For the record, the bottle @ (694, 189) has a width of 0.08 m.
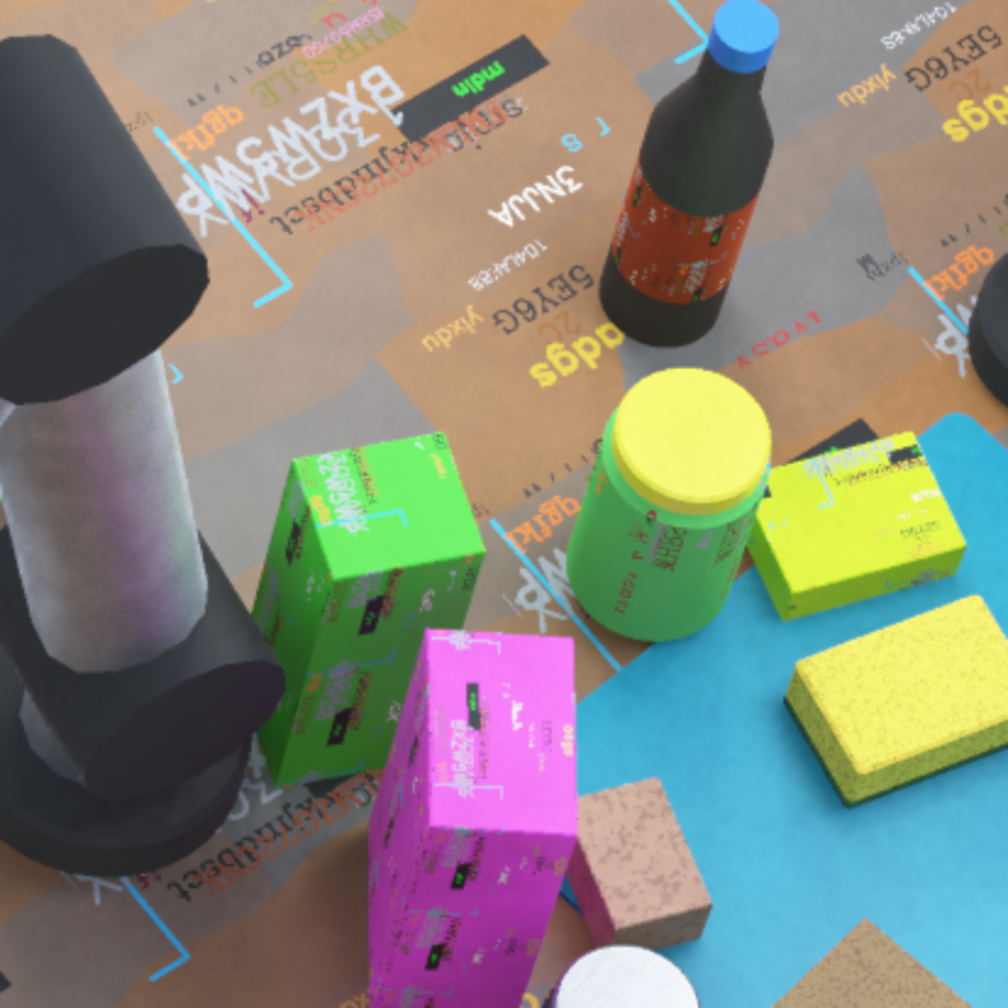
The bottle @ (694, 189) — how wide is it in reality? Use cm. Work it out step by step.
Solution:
Real size = 8.0 cm (from the question)
There's nothing to calculate: the width is 8.0 cm.
